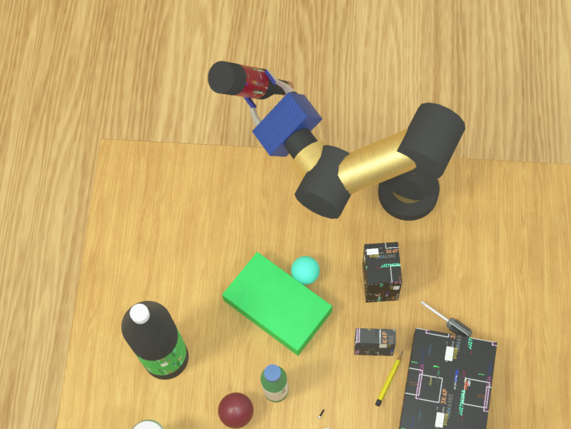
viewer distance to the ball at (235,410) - 1.9 m
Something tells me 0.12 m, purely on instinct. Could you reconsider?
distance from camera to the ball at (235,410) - 1.9 m
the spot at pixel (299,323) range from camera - 1.98 m
